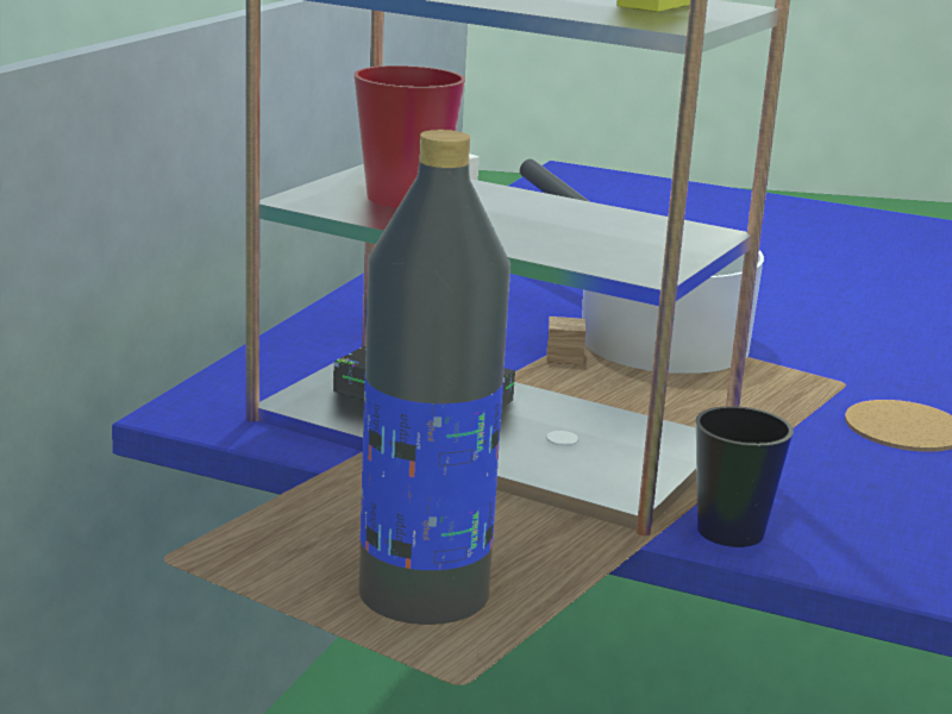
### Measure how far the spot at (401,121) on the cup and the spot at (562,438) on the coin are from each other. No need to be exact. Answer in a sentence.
A straight line from the spot at (401,121) on the cup to the spot at (562,438) on the coin would be 11 inches long.

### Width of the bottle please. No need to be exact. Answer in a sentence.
The true width of the bottle is 3 inches.

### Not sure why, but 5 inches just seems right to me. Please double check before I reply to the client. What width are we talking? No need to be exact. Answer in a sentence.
Edge to edge, the bottle spans 3 inches.

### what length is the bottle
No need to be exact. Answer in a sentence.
The longest visible dimension of the bottle is 12 inches.

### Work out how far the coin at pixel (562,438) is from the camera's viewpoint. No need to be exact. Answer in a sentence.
The coin at pixel (562,438) is at a depth of 49 inches.

